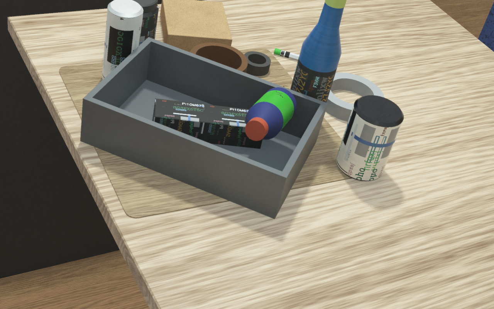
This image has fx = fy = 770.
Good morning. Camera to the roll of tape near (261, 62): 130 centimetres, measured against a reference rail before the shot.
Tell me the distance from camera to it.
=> The depth is 130 centimetres.
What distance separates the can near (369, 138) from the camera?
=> The camera is 106 centimetres from the can near (369, 138).
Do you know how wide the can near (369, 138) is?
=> 7 centimetres wide.
